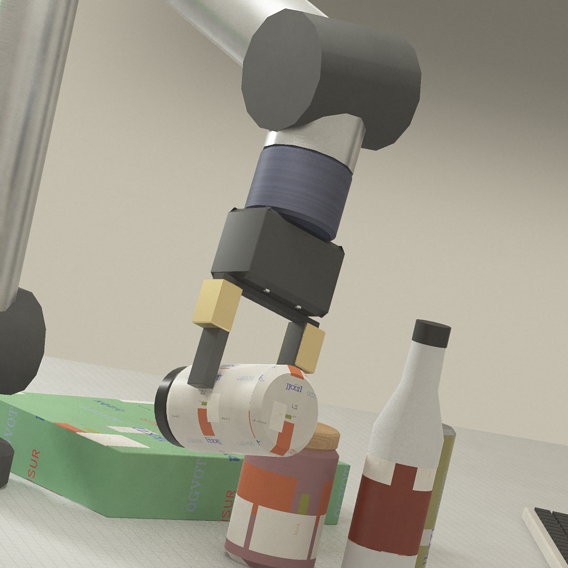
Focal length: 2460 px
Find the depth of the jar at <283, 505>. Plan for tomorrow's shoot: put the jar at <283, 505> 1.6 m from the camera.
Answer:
Close to 2.04 m.
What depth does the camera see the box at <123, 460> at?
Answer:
2.12 m from the camera.
